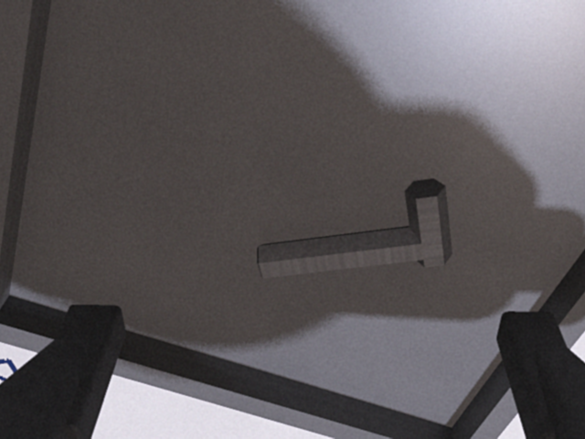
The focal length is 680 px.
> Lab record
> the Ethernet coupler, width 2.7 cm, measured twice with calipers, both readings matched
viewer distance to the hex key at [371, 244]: 12.8 cm
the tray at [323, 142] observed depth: 12.3 cm
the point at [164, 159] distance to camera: 12.8 cm
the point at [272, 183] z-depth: 12.9 cm
